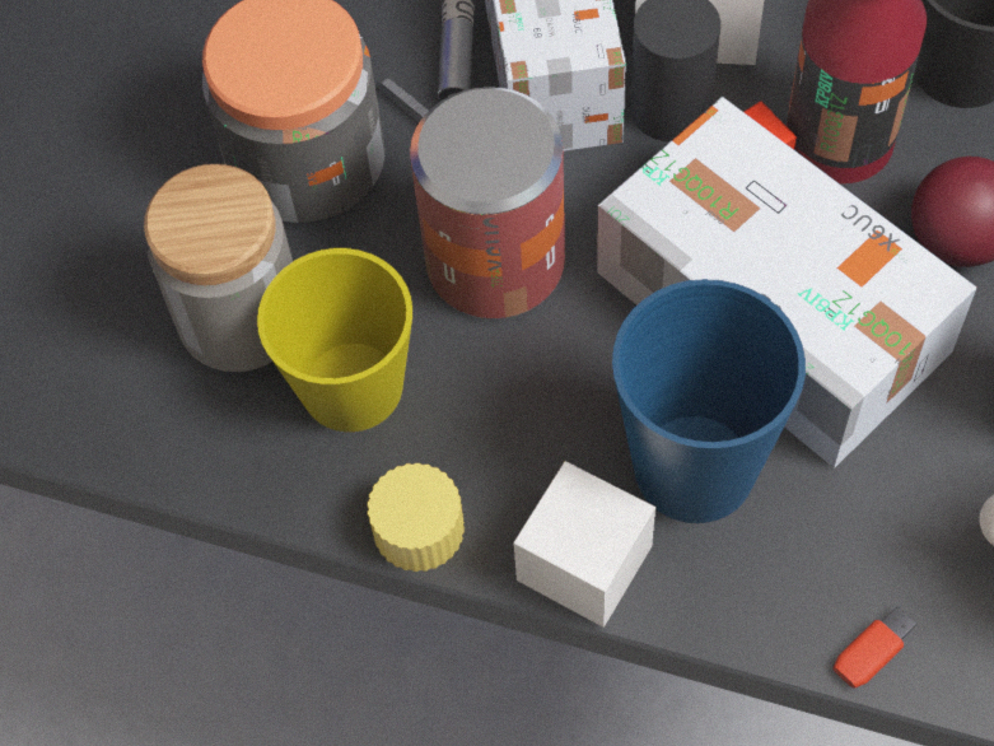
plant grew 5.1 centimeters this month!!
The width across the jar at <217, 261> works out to 6.5 centimeters.
